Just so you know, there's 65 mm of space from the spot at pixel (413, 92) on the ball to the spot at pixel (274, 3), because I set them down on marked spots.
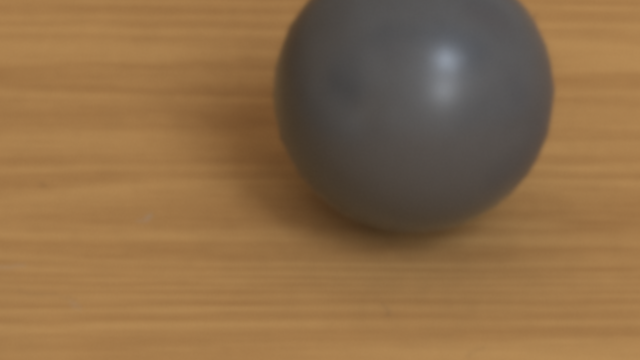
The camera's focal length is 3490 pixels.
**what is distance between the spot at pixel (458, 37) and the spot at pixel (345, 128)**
around 16 mm

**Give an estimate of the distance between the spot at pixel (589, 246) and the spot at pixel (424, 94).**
around 34 mm

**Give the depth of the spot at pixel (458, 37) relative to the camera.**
around 392 mm

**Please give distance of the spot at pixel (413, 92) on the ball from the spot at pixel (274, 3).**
65 mm

